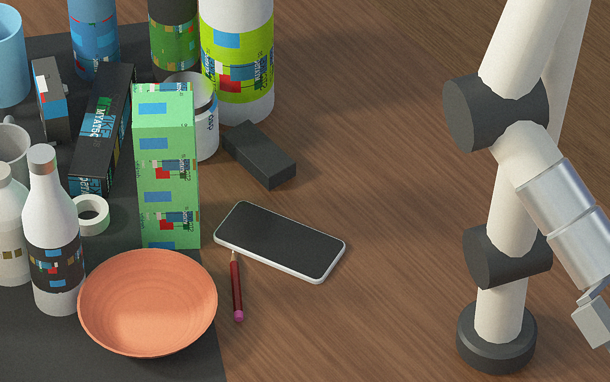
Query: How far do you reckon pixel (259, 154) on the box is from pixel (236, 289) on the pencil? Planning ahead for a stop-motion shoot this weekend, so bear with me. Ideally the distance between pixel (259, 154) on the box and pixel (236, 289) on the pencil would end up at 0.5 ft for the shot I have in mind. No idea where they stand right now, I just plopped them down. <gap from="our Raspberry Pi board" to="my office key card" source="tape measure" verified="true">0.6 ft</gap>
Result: 0.6 ft
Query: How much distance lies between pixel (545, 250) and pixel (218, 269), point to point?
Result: 1.3 ft
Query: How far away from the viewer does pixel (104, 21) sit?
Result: 7.5 ft
